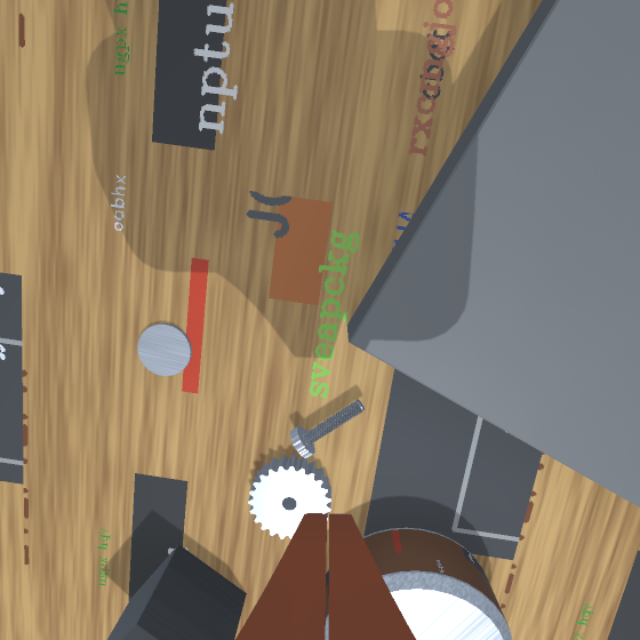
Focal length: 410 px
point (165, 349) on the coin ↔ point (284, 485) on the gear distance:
8.3 centimeters
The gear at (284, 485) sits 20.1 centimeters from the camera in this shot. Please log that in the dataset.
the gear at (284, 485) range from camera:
20.1 centimeters
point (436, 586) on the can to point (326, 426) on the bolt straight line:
8.3 centimeters
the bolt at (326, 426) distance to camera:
19.5 centimeters
